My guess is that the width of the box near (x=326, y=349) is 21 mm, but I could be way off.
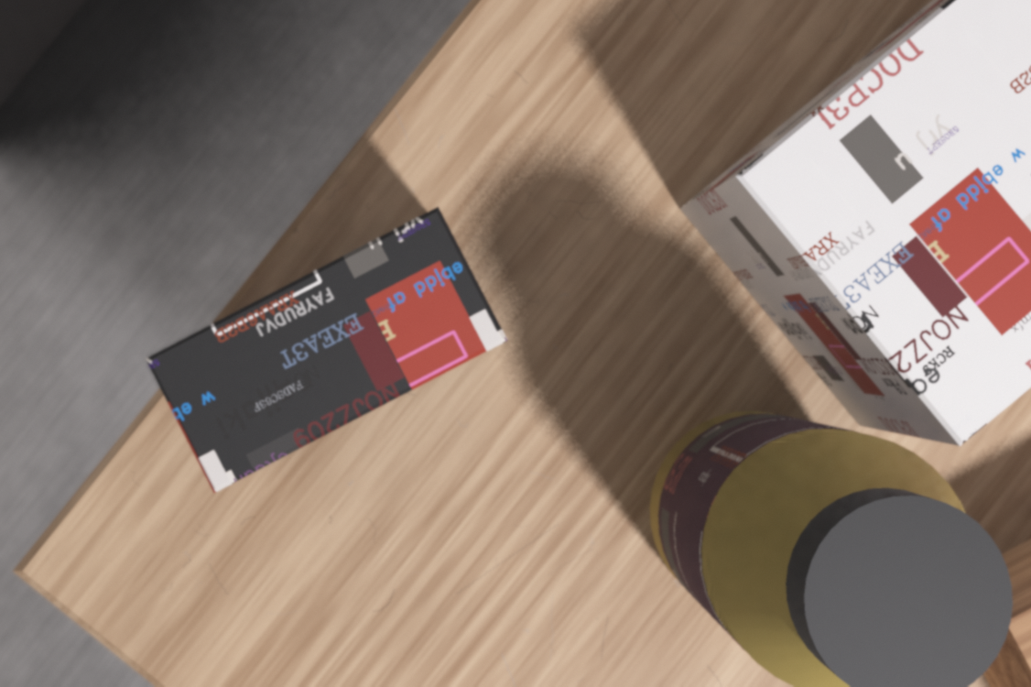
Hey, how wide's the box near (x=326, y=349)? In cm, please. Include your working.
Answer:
Depth ~ 30.3 cm
Edge pixels: (291, 282), (360, 416)
Span in pixels = sqrt((360 - 291)**2 + (416 - 282)**2) = 151 px
Focal length ~ 1640 px
True span = depth * span in pixels / focal length = 30.3 * 151 / 1640 = 2.8 cm
